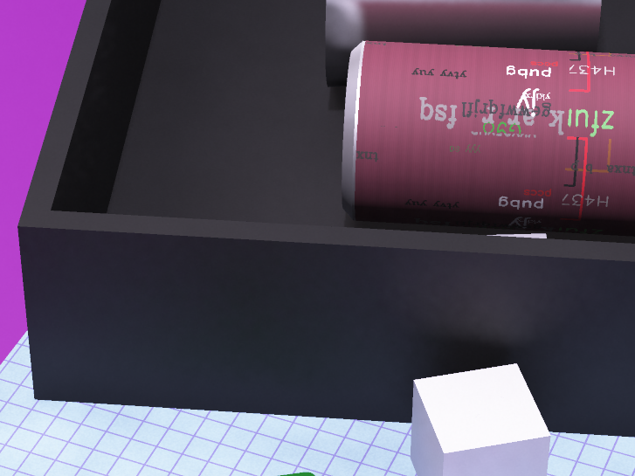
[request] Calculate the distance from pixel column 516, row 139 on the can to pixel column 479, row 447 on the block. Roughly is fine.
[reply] 14 cm
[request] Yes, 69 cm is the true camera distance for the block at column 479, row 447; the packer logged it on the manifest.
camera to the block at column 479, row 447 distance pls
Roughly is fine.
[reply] 69 cm
